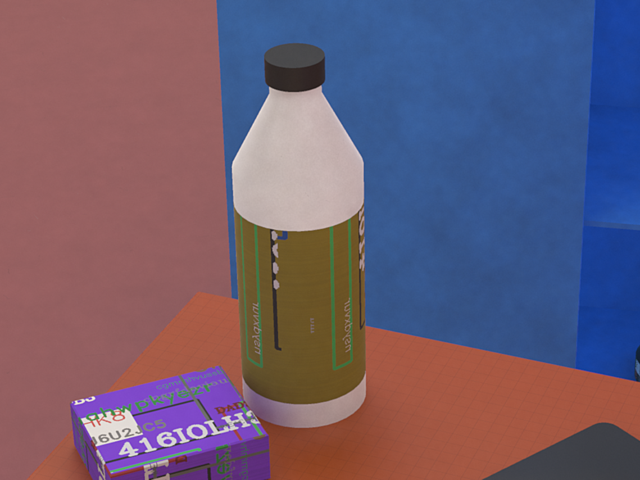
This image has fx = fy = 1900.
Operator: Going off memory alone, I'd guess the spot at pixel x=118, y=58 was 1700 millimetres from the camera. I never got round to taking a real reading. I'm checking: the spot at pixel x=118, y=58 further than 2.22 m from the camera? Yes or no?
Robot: yes
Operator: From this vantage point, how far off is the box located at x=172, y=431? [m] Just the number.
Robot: 0.955
